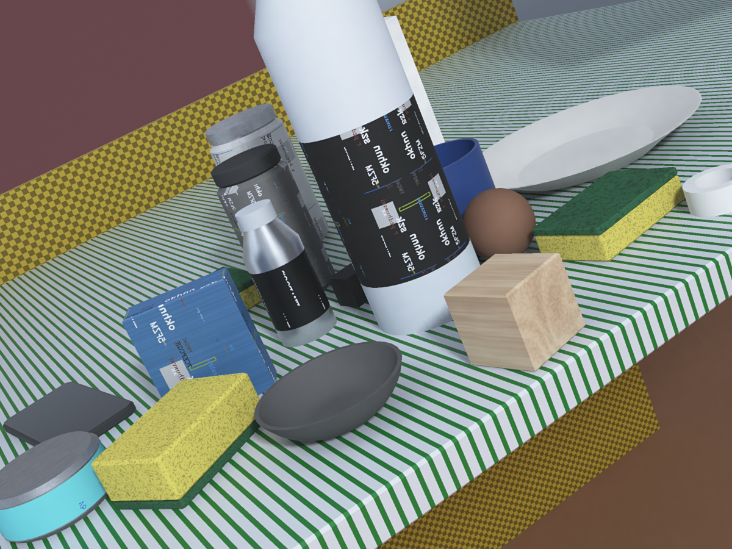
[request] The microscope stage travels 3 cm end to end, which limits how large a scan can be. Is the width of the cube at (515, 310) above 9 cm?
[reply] no
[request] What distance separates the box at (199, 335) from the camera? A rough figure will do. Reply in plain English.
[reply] The camera is 72 cm from the box at (199, 335).
